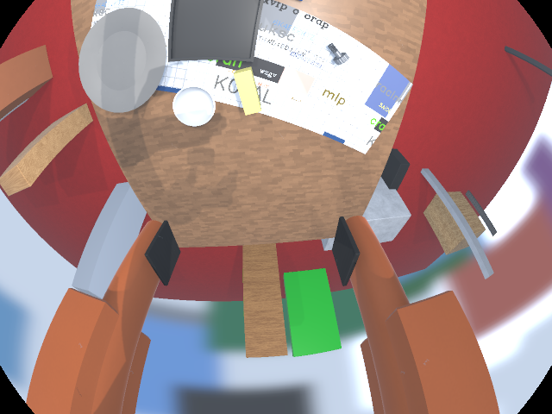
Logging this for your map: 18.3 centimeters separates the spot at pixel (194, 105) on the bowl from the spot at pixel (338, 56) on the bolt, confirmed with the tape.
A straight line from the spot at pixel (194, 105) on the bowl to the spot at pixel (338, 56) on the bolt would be 18.3 centimeters long.
